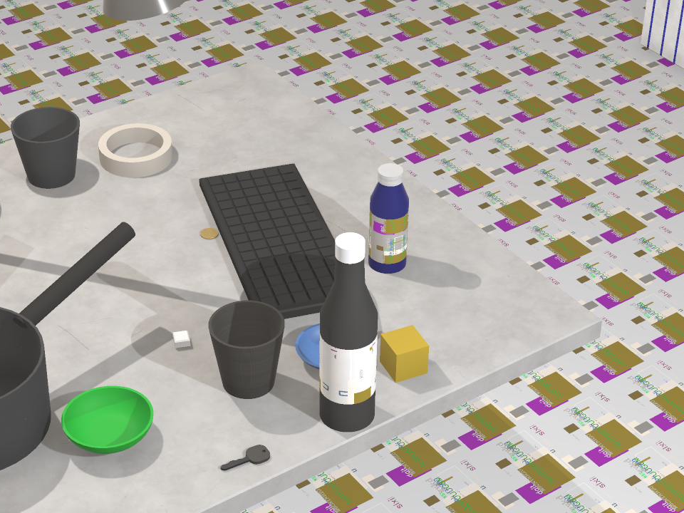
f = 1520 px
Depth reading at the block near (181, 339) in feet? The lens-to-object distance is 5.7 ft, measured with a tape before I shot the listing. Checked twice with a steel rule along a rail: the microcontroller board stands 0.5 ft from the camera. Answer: 5.7
